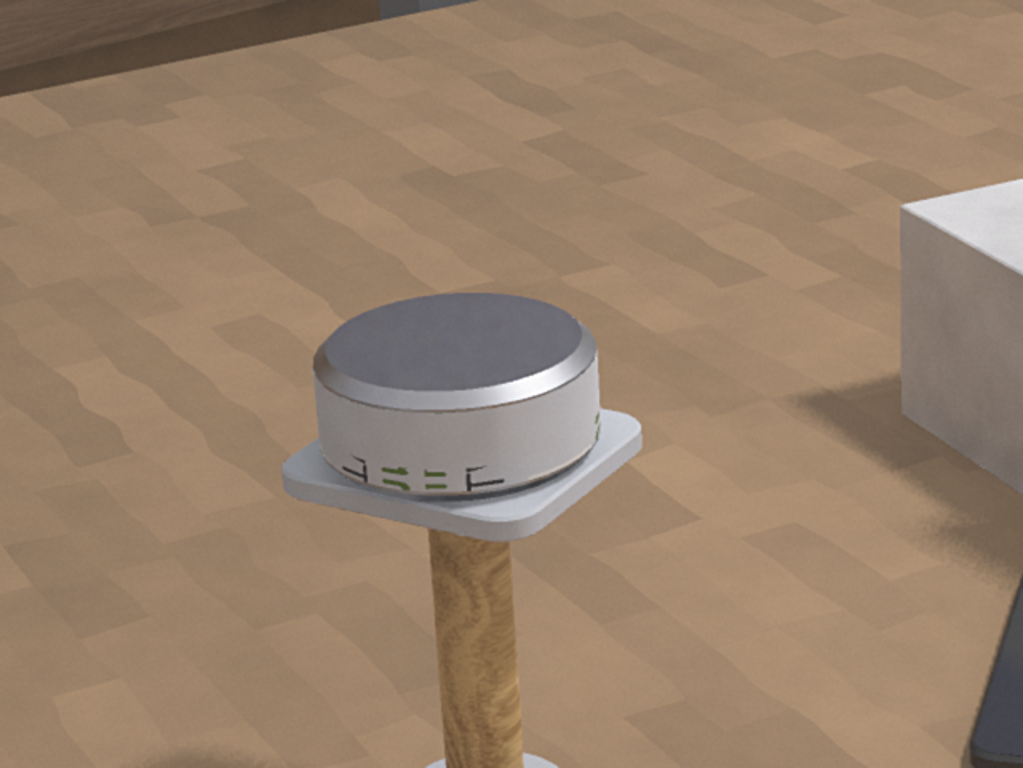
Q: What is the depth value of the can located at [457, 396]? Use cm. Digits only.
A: 85.7
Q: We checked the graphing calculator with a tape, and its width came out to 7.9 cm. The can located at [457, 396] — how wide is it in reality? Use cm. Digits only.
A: 8.4
